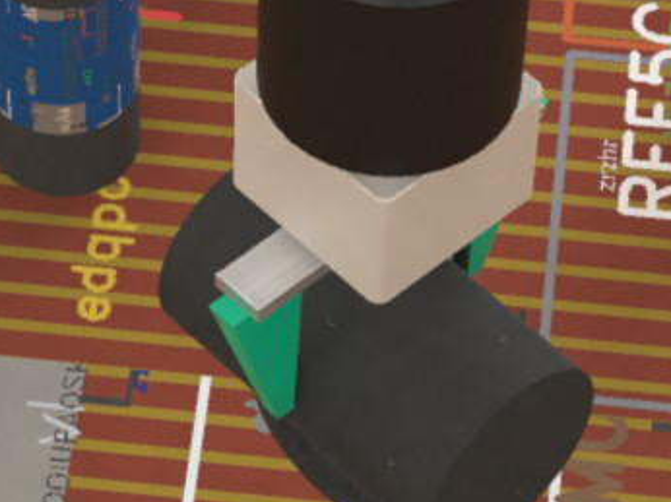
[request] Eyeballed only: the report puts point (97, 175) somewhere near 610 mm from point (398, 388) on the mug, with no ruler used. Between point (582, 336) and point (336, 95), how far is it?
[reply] Approx. 582 mm.
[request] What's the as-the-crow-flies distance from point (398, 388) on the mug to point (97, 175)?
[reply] Approx. 521 mm.
